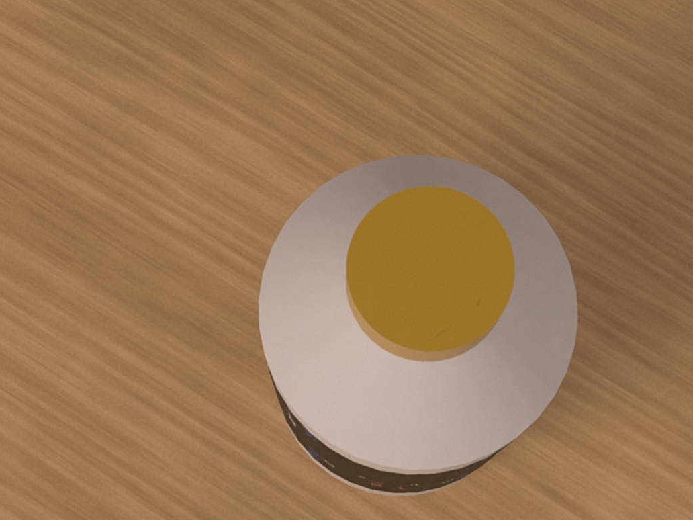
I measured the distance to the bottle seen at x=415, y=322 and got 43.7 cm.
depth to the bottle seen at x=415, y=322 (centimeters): 43.7
